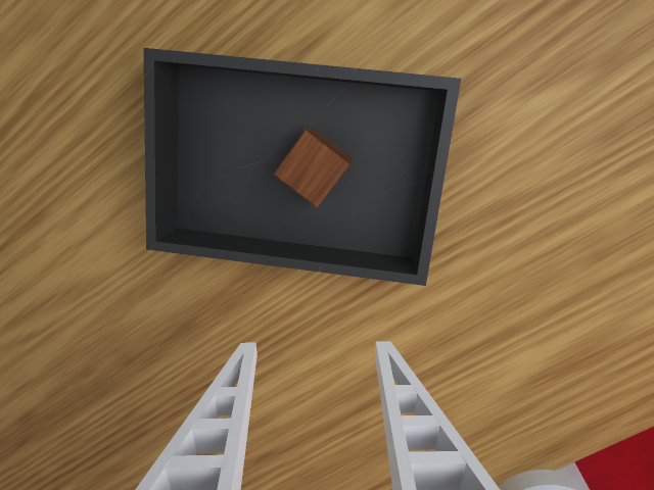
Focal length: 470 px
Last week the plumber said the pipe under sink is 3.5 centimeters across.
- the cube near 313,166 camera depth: 31 centimeters
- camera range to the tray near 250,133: 34.5 centimeters
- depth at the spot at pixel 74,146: 36.6 centimeters
